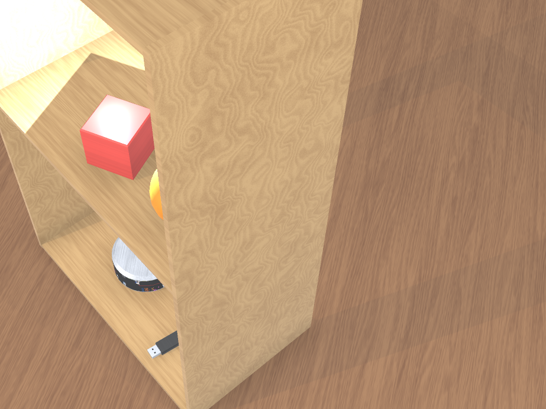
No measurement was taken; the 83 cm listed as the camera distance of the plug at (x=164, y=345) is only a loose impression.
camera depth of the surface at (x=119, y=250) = 99 cm
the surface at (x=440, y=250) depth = 105.8 cm
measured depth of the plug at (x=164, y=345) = 94.6 cm
